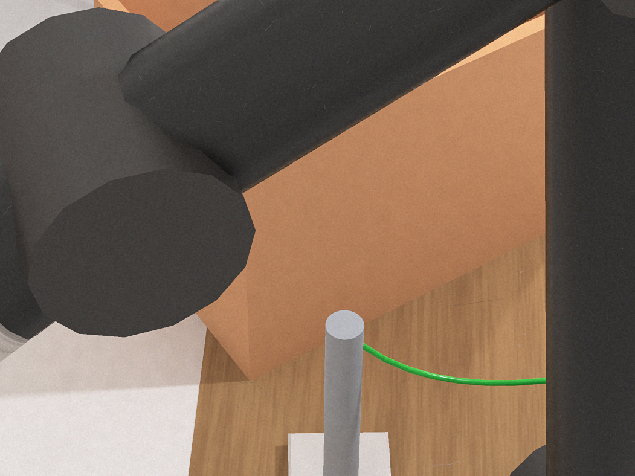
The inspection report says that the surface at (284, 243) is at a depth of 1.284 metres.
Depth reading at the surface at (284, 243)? 1.284 metres
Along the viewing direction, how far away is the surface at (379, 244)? 1.35 metres
